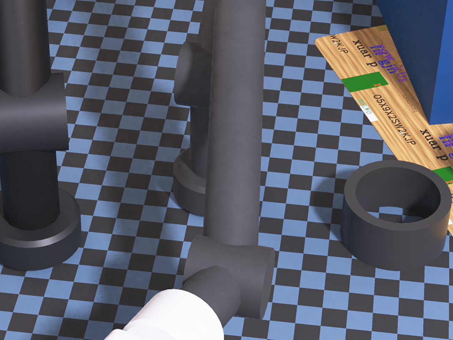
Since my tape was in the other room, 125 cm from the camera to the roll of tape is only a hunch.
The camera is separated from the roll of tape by 124 cm.
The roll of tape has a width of 9 cm.
